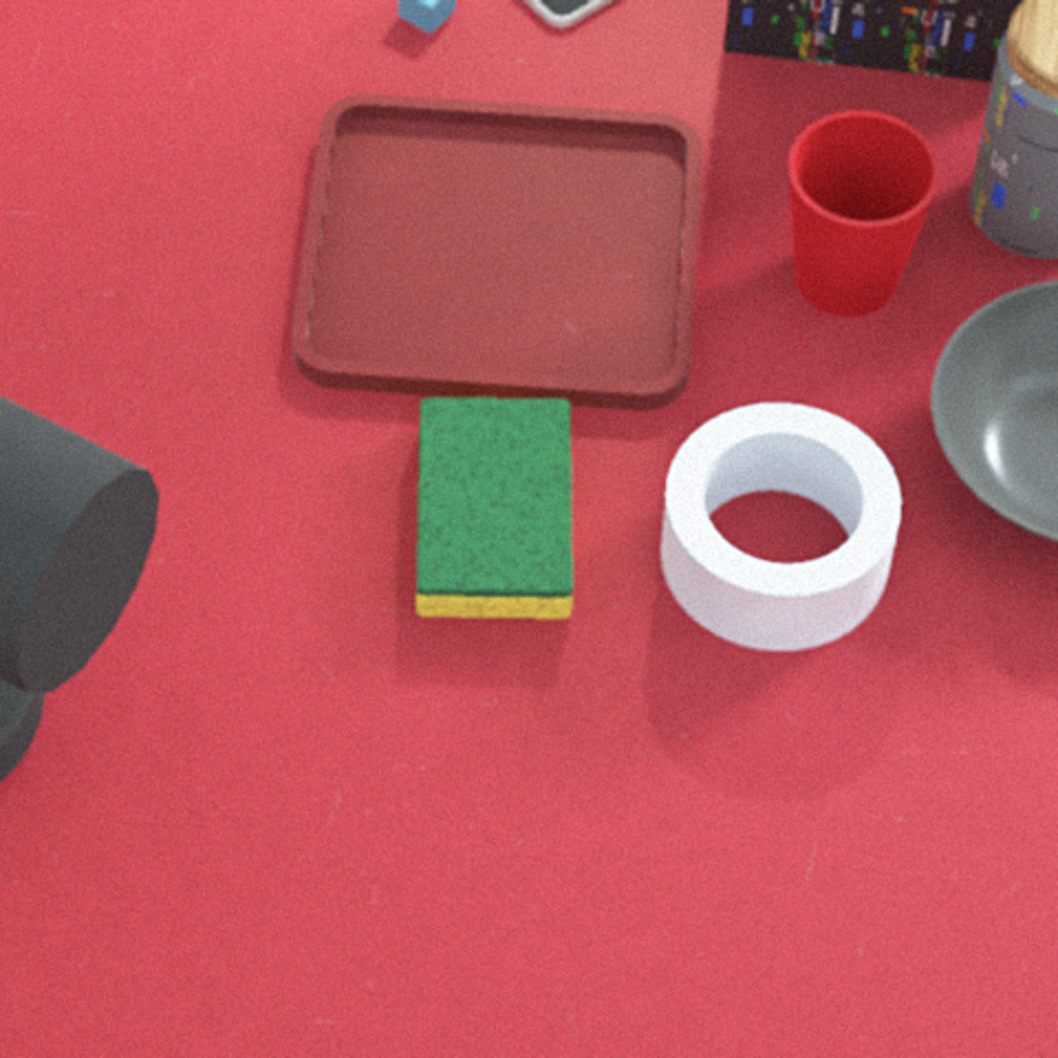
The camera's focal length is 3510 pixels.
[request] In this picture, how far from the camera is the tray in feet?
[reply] 5.8ft.
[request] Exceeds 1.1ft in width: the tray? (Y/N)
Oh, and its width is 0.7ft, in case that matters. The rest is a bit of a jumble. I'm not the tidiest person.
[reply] N.
